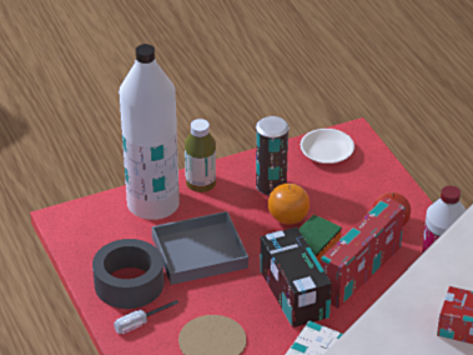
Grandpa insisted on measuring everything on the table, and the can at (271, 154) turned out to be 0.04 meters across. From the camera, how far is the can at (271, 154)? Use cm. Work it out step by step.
Physical size ≈ 4.0 cm, as given
Endpoints: (256, 155), (287, 155)
Apparent size = 287 − 256 = 31 px
Focal length ≈ 1470 px
Distance from the camera = focal length × physical size ÷ apparent size = 1470 × 4.0 ÷ 31 = 189.7 cm
